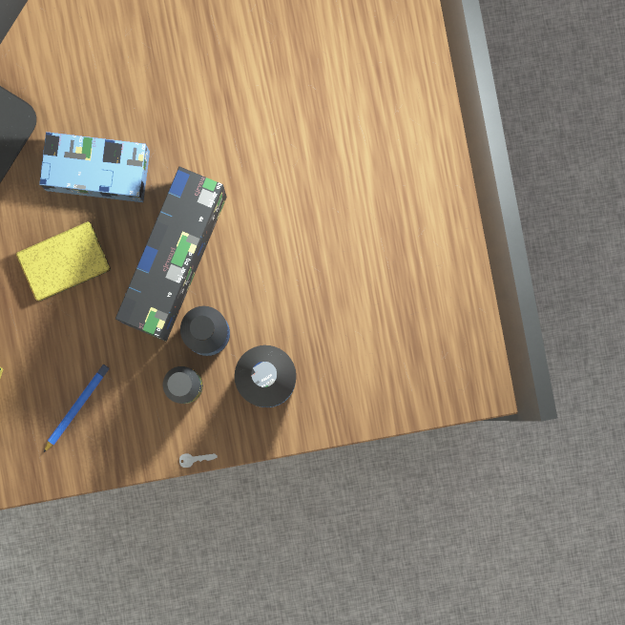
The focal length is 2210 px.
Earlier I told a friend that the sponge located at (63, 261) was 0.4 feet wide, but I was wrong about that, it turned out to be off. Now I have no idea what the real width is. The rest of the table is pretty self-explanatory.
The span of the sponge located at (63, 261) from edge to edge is 0.2 feet.
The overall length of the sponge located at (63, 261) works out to 0.3 feet.
